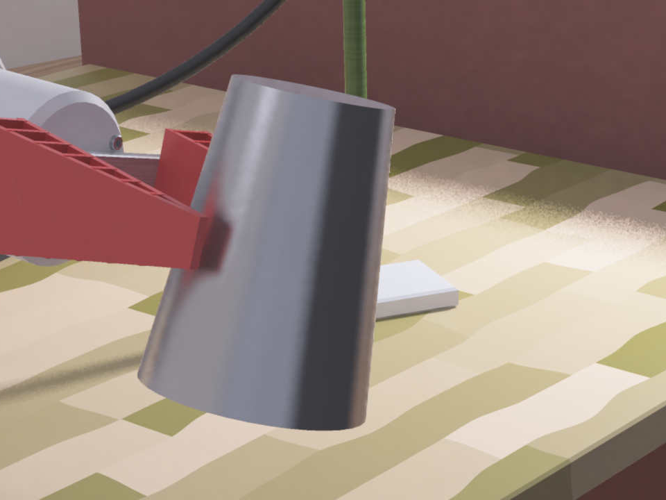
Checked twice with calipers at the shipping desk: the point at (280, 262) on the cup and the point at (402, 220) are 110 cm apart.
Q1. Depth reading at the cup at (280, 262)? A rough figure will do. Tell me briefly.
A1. Depth: 54 cm.

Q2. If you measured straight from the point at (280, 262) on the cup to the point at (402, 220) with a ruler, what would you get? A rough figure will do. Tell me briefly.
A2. Straight line: 110 cm.

